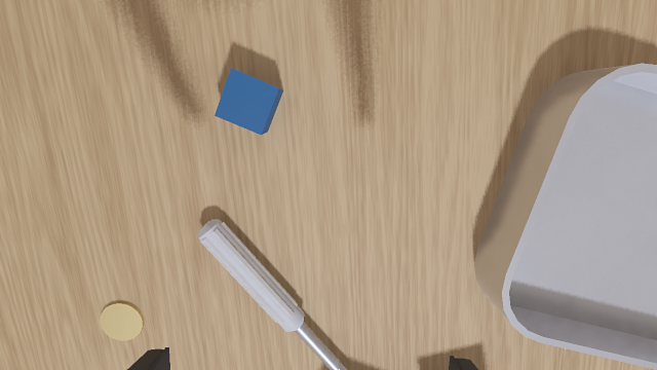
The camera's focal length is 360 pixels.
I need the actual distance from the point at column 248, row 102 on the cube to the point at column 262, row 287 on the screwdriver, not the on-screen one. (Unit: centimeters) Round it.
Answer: 10
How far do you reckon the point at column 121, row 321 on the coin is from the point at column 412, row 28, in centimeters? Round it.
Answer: 23
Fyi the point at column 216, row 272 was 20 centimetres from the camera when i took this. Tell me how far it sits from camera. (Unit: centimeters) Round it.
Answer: 20
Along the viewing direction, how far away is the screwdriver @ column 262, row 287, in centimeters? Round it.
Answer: 19
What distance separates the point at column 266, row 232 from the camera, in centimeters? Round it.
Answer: 20
